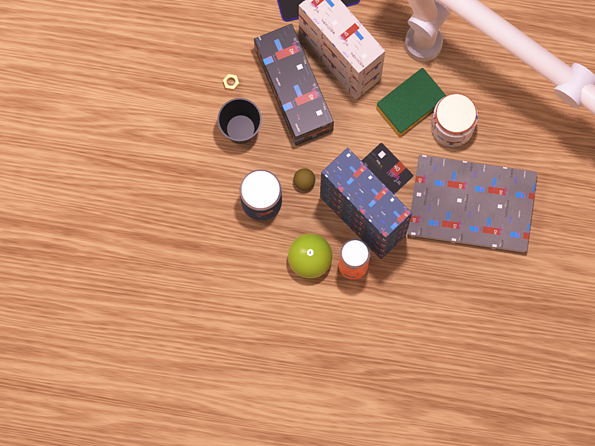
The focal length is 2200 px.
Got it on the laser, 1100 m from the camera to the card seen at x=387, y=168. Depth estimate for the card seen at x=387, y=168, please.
1100 m can't be right. It looks like about 4 m.

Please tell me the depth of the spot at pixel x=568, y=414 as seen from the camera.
about 3.92 m

